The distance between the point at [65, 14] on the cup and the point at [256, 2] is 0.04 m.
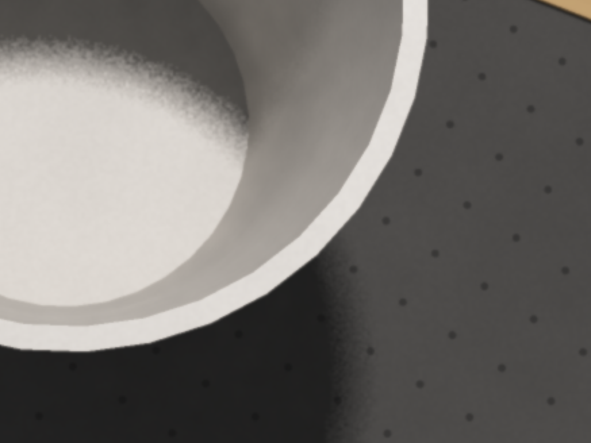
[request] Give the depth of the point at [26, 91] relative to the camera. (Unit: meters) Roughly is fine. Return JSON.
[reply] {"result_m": 0.55}
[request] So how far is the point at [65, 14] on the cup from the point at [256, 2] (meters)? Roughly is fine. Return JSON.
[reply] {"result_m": 0.04}
